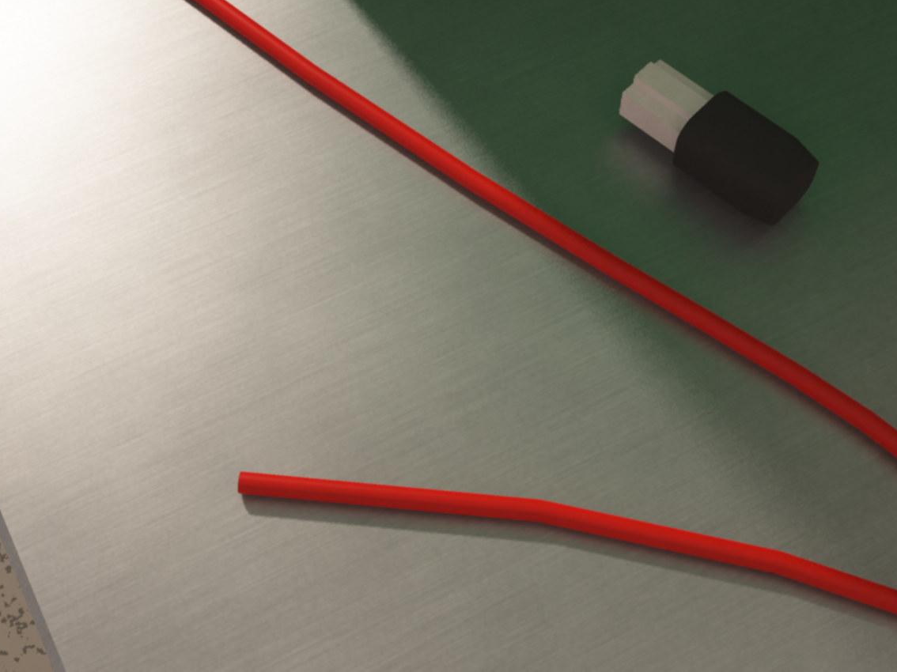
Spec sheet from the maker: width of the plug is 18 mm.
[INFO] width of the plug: 18 mm.
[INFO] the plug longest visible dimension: 42 mm.
